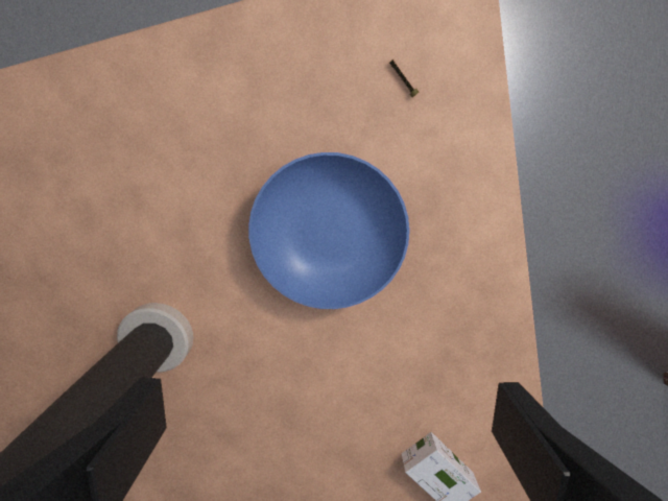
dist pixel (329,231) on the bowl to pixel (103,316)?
~314 millimetres
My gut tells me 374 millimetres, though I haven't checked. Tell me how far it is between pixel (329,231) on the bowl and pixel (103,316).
I'd say 314 millimetres.
